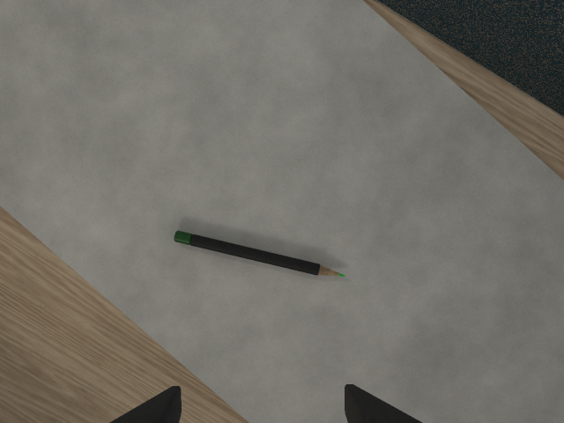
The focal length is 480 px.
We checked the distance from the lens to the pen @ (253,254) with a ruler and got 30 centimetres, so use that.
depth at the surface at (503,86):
30.6 centimetres
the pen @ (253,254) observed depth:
30 centimetres
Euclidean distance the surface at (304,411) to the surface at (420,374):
7.9 centimetres
